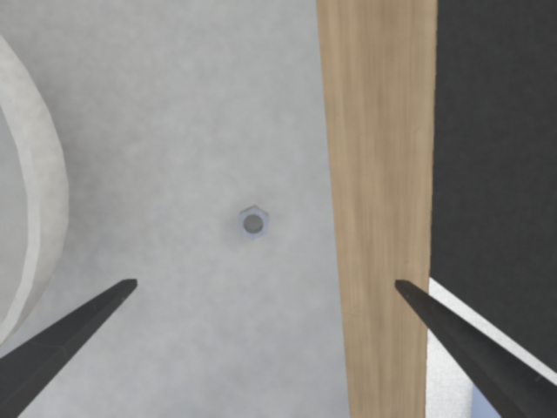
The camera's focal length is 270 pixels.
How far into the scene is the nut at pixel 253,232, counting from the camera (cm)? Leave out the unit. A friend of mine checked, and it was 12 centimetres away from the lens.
12

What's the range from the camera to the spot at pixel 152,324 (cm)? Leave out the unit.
13.2

